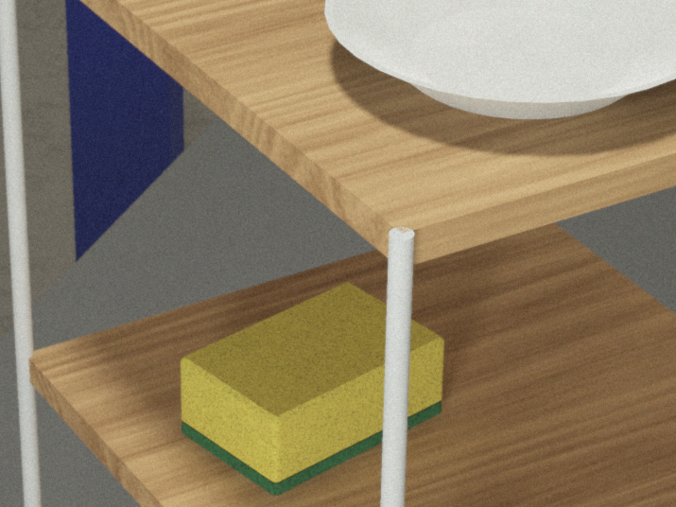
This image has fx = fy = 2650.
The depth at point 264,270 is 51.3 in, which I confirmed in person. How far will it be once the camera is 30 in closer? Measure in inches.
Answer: That would be 21.3 in.
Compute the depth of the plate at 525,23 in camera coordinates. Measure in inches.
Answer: 29.6 in from the camera.
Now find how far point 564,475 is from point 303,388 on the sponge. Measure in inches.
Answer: I get 3.5 in.
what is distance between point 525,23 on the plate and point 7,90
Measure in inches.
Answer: It comes to 7.5 in.
